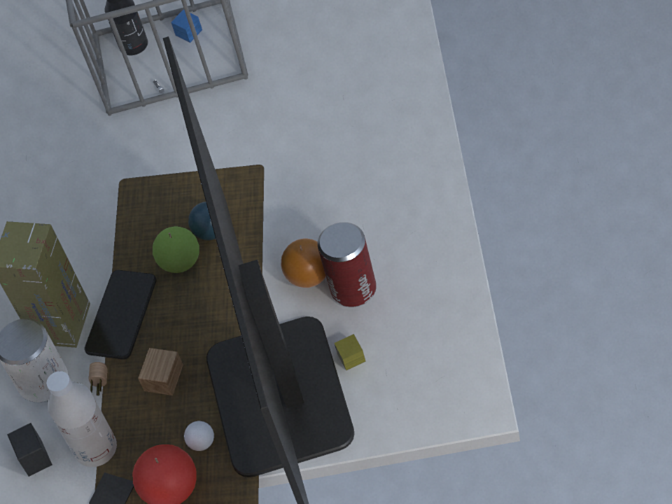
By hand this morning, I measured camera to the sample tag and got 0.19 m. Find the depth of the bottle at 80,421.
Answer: 2.24 m
